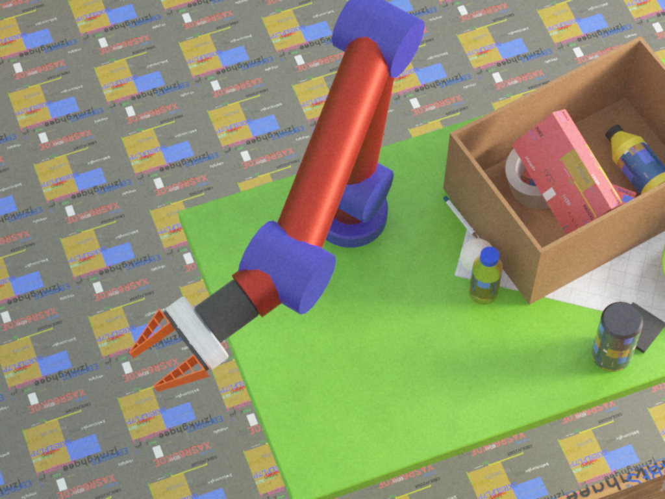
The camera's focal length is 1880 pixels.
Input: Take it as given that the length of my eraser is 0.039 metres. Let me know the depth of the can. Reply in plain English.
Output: Approximately 2.91 metres.
